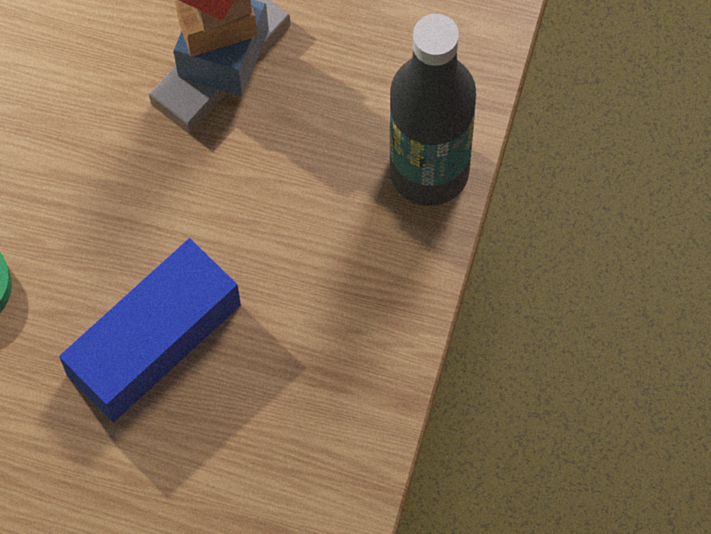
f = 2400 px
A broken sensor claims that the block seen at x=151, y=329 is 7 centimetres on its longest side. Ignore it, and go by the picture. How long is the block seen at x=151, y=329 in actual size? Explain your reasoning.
Distance from the camera ≈ 173.5 cm
Opposite edges: (82, 392), (219, 267)
Apparent size = √((219 - 82)² + (392 - 267)²) = 185 px
Actual size = distance from the camera × apparent size / focal length = 173.5 × 185 / 2400 = 13.4 cm
